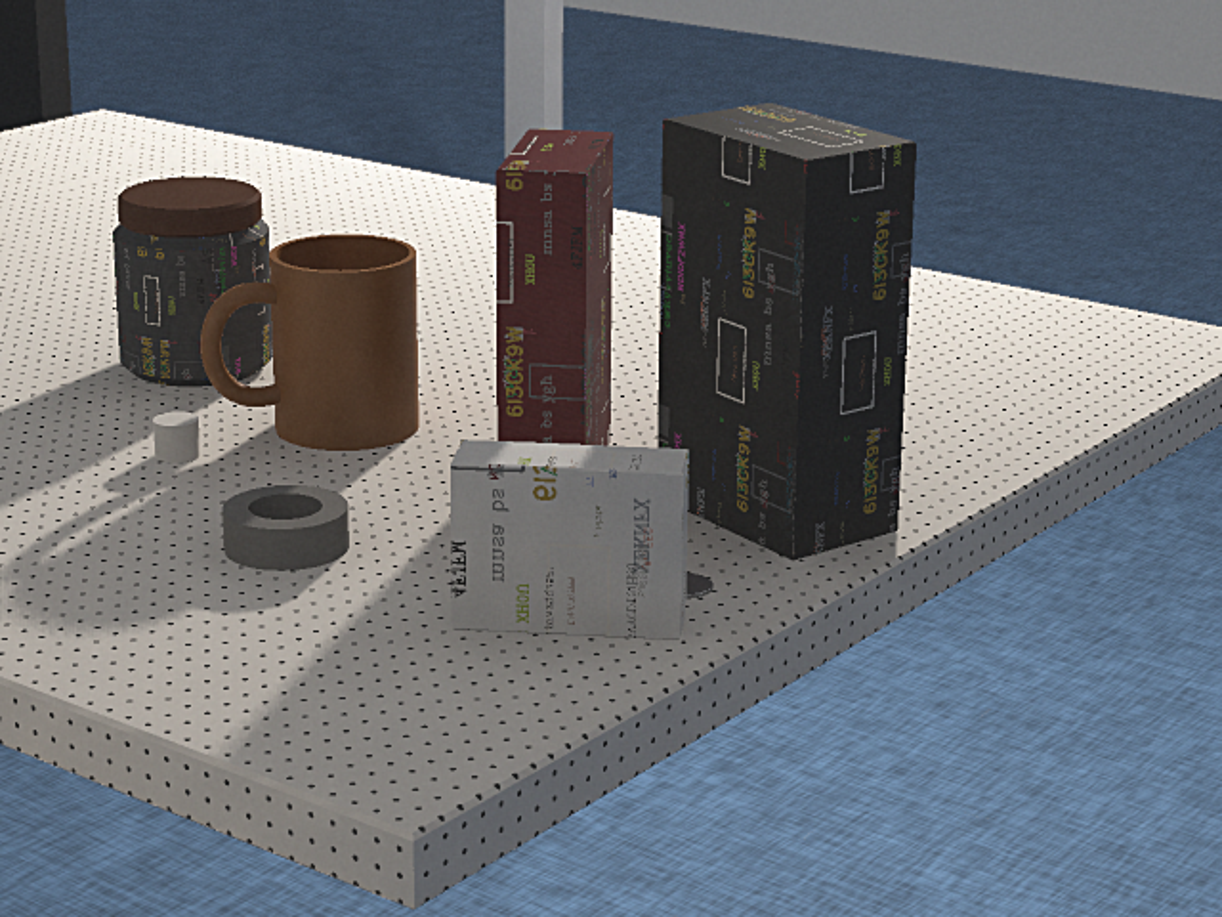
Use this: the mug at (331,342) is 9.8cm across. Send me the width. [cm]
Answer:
9.8
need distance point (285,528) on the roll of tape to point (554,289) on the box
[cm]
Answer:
15.5
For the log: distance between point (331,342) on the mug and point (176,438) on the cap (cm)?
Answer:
8.2
